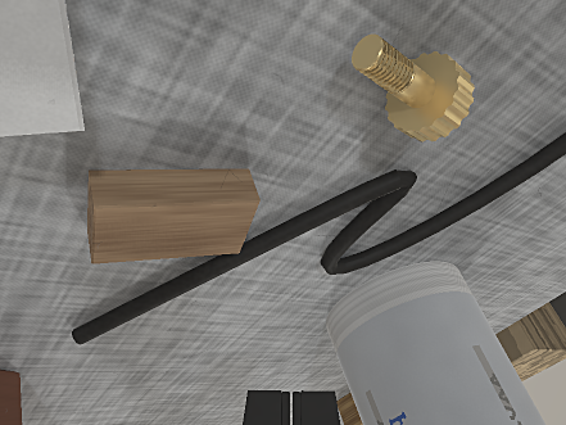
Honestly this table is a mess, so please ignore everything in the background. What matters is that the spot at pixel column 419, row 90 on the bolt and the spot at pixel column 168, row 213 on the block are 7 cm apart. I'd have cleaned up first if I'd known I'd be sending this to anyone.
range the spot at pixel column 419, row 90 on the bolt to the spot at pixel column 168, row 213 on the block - 7 cm
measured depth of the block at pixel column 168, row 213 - 14 cm
